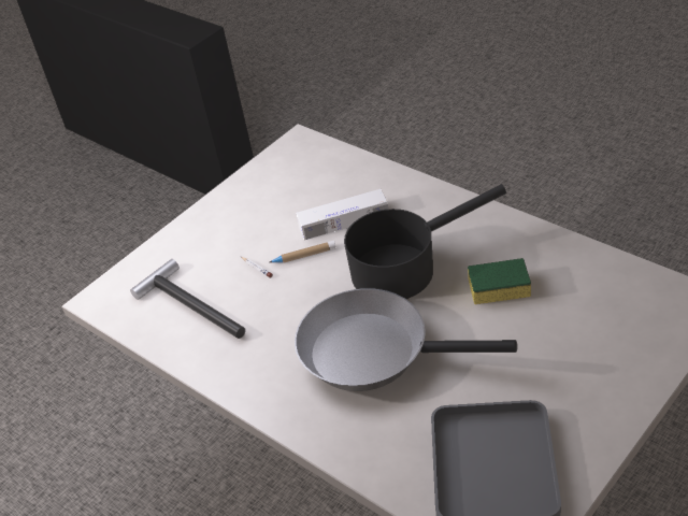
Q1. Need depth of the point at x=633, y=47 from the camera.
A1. 3.69 m

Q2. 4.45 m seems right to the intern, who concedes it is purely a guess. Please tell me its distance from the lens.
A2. 3.69 m

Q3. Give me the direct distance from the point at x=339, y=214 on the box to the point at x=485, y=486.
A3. 0.71 m

